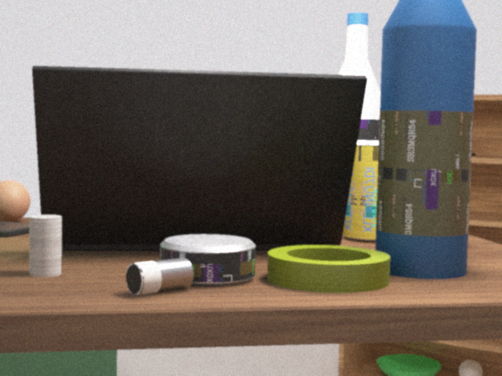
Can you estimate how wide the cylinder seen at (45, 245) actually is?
~0.027 m.
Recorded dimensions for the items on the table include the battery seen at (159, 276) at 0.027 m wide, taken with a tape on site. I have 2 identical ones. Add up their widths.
0.054 m.
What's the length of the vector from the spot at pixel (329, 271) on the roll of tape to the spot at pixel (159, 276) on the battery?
~0.15 m.
